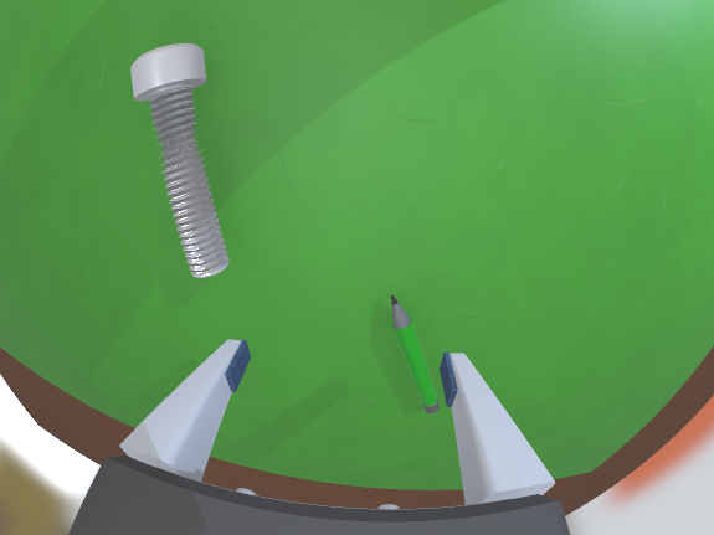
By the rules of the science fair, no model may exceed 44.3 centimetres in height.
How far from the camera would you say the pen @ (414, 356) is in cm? 16 centimetres
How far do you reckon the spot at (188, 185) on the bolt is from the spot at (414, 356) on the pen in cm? 13.9 centimetres
